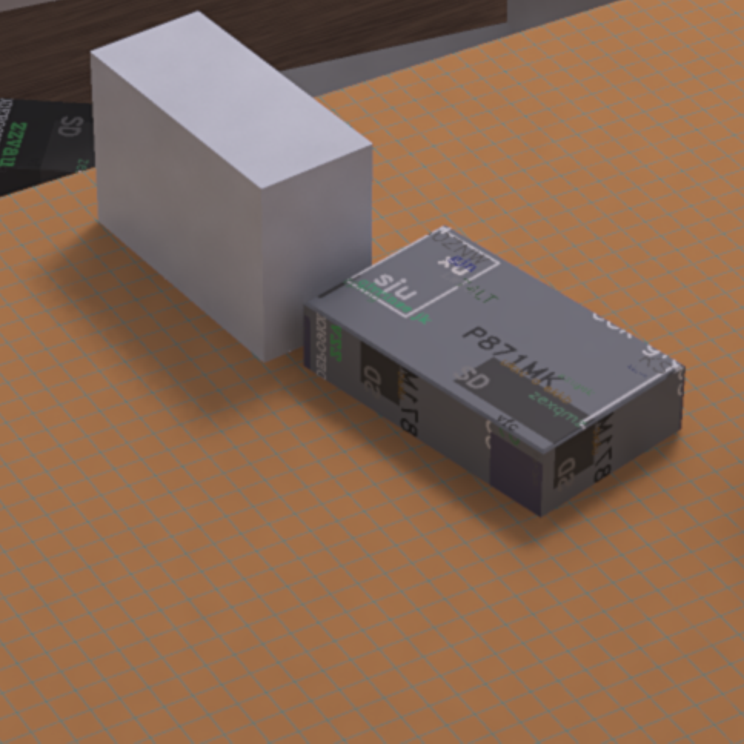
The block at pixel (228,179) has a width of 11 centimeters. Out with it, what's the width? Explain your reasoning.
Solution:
True size = 11.0 cm (given)
So the width is 11.0 cm.
